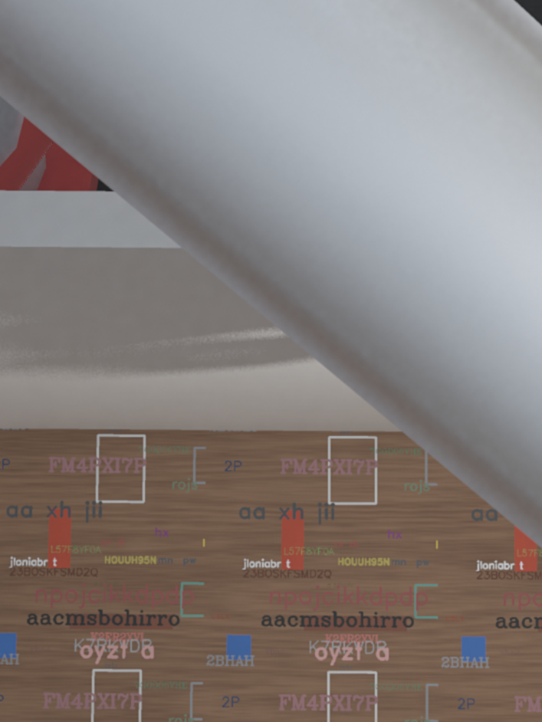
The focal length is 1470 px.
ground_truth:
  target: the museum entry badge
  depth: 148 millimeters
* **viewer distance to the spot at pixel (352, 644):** 1495 millimeters.
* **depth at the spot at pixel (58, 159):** 885 millimeters.
